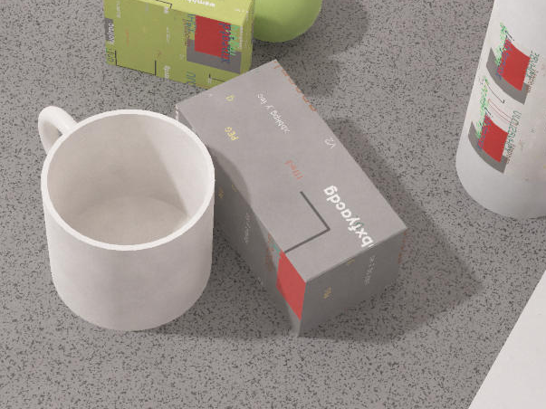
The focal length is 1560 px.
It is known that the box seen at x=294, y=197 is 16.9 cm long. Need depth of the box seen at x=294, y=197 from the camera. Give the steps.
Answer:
Physical span = 16.9 cm (given)
Opposite edges: (214, 87), (365, 298)
Span in the image = √((365 - 214)² + (298 - 87)²) = 259 px
Distance = focal length × physical span / span in the image = 1560 × 16.9 / 259 = 101.8 cm
